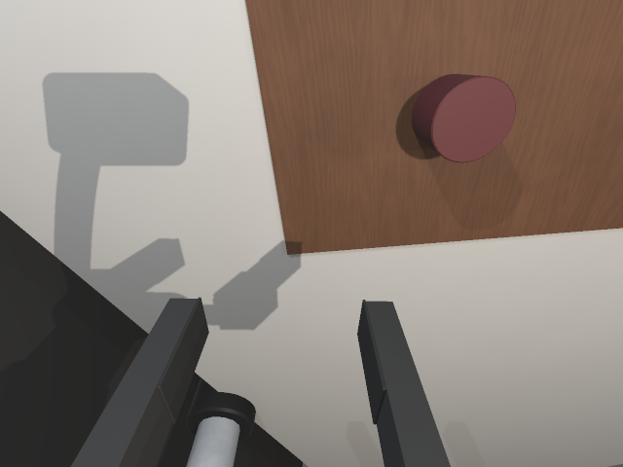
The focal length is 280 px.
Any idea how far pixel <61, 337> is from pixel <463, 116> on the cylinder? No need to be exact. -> I'd say 52 cm.
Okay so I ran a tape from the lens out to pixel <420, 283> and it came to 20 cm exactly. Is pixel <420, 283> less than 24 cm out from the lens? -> Yes.
